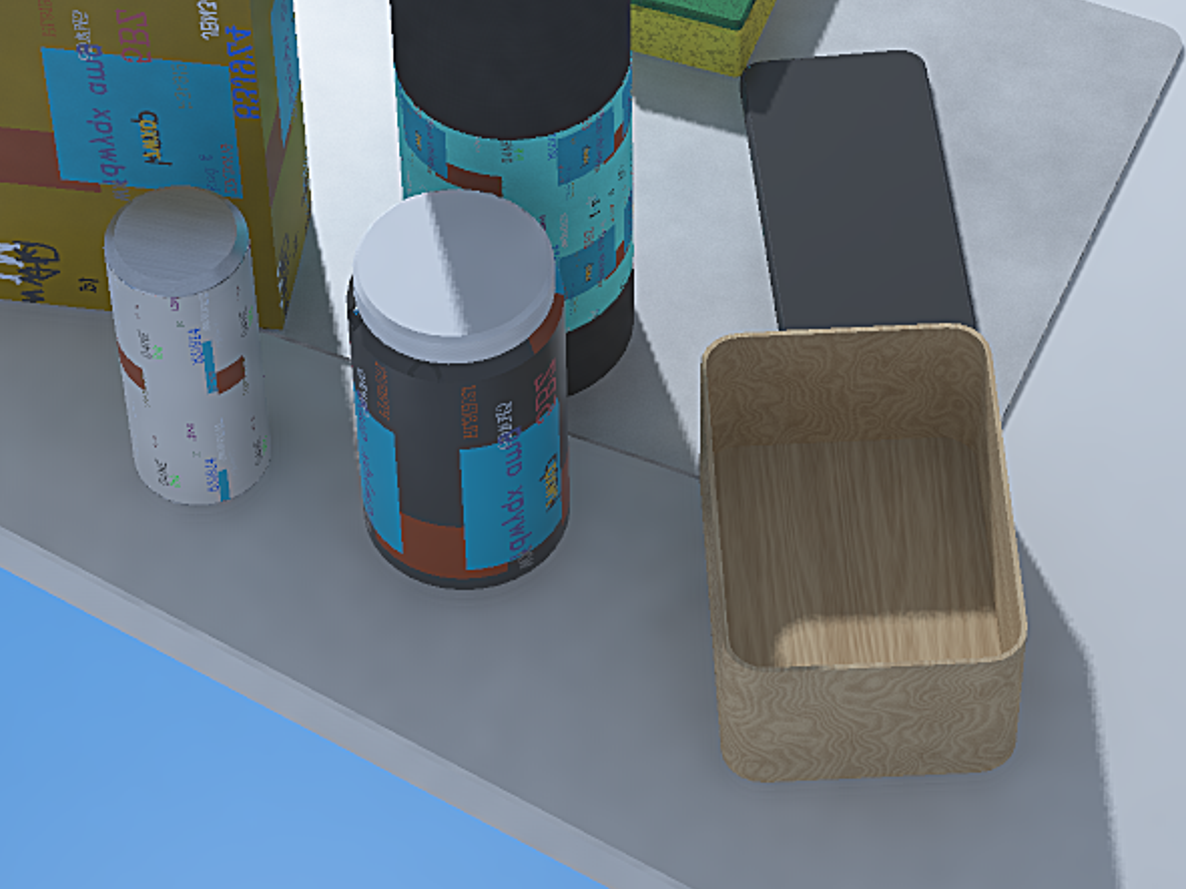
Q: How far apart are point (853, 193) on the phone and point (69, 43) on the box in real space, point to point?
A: 0.34 meters
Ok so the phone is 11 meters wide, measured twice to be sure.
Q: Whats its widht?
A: About 0.08 meters, going by the photo. Is 11 meters a typo?
